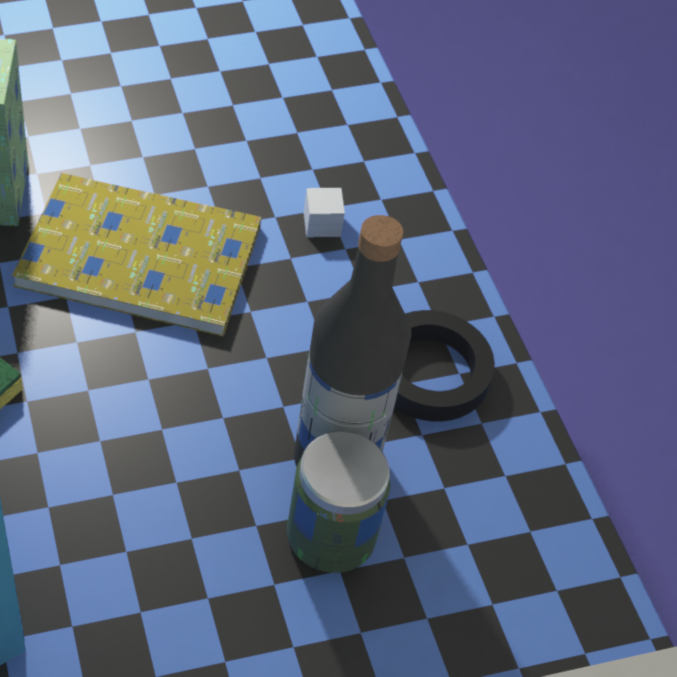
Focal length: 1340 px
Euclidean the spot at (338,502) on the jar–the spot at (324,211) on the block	0.383 m
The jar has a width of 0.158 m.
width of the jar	0.158 m
